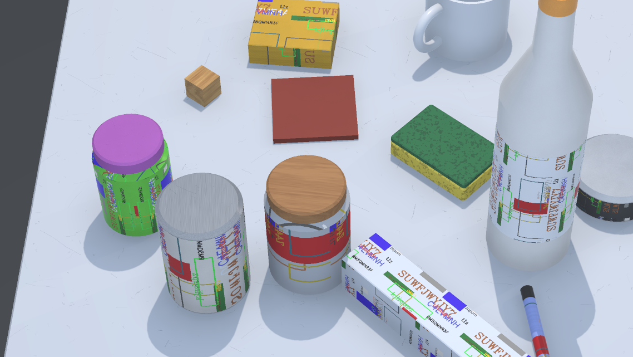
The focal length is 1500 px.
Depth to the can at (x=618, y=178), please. 1.35 metres
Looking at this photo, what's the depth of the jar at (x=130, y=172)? 1.3 metres
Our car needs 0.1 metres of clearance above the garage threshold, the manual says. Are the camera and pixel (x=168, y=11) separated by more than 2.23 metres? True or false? false
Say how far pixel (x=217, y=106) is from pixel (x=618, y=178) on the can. 0.4 metres
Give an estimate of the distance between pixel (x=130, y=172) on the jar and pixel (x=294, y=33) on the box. 0.28 metres
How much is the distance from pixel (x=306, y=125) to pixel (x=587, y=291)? 0.32 metres
